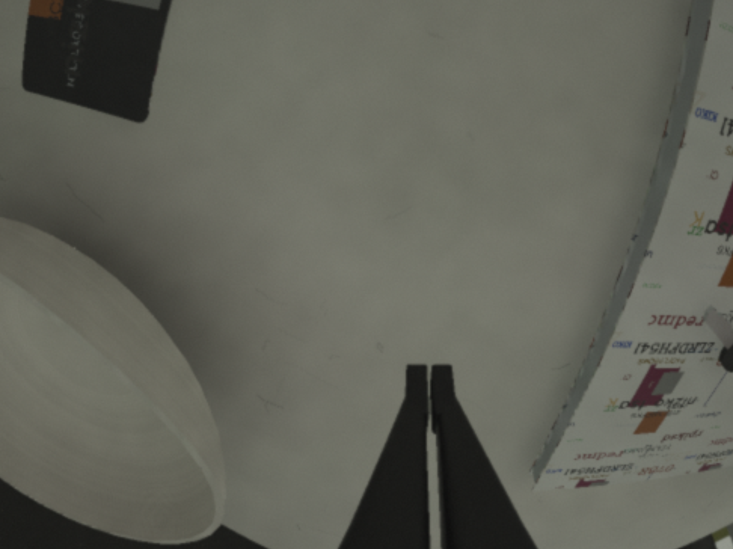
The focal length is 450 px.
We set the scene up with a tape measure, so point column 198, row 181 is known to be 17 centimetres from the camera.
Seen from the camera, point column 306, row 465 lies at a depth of 28 centimetres.
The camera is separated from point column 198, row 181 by 17 centimetres.
